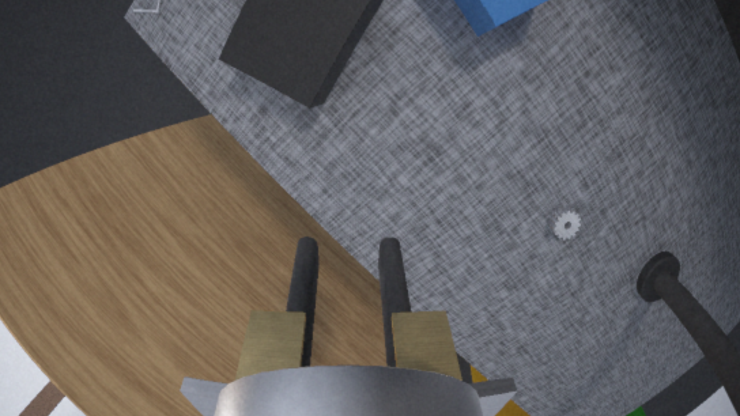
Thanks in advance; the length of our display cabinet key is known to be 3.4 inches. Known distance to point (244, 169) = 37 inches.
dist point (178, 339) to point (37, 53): 85 inches
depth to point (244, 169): 37 inches
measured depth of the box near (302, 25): 10 inches
